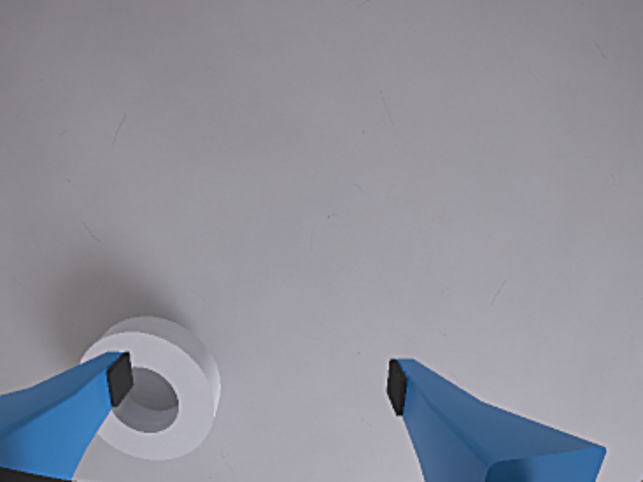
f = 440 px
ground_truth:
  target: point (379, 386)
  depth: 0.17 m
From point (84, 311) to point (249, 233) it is 0.074 m.
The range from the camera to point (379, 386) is 0.17 m.
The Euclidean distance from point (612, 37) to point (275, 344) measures 0.201 m.
